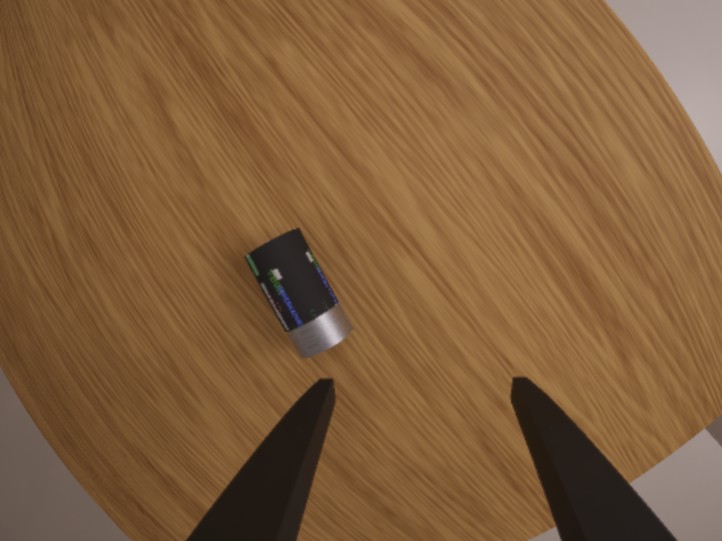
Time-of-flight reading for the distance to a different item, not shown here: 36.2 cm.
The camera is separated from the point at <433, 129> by 19.6 cm.
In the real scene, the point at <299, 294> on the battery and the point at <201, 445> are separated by 17.5 cm, point to point.
